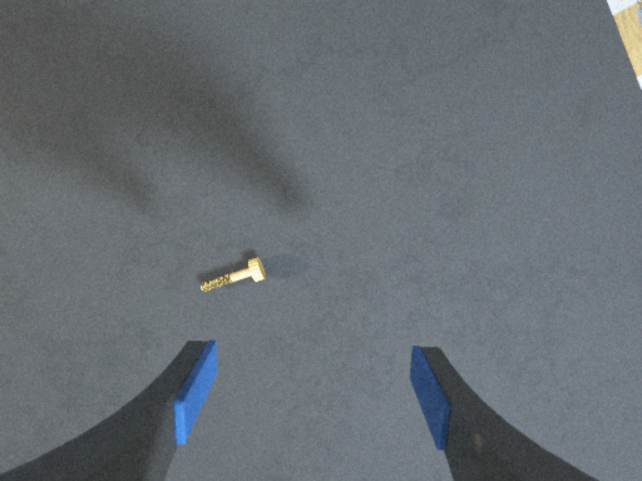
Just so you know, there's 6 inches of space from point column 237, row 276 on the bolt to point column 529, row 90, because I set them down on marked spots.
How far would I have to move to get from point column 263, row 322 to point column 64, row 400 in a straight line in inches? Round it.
4
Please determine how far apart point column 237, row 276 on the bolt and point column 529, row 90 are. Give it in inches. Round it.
6
